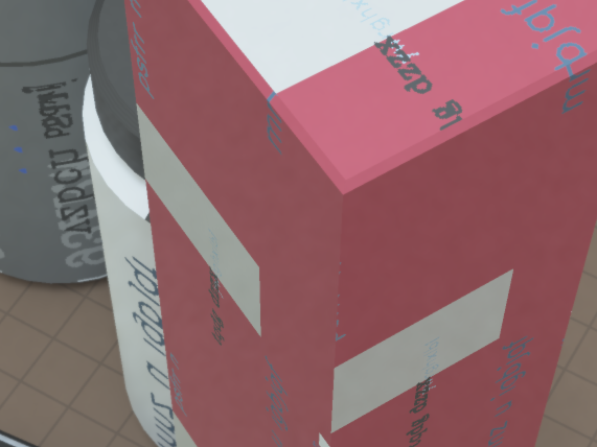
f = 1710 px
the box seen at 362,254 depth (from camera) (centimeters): 17
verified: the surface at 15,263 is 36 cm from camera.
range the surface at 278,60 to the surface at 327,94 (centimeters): 0.6
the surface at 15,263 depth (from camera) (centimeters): 36
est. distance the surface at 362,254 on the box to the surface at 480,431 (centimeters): 6.2
